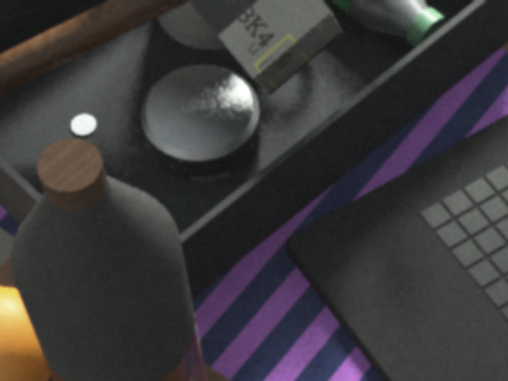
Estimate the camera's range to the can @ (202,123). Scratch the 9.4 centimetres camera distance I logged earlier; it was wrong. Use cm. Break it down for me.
Actual size ≈ 8.3 cm
Edge pixels: (142, 124), (259, 124)
Apparent size = 259 − 142 = 117 px
Focal length ≈ 1400 px
Depth = focal length × actual size ÷ apparent size = 1400 × 8.3 ÷ 117 = 99.3 cm
